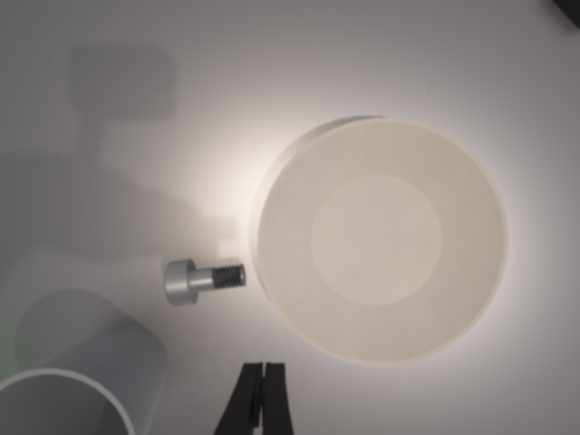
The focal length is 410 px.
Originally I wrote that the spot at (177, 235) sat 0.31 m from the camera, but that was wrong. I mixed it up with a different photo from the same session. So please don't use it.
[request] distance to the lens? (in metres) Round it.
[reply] 0.29
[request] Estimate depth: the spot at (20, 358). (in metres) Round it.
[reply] 0.3
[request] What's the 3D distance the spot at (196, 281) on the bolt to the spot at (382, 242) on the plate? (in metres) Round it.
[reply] 0.13
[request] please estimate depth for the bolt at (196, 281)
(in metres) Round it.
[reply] 0.27
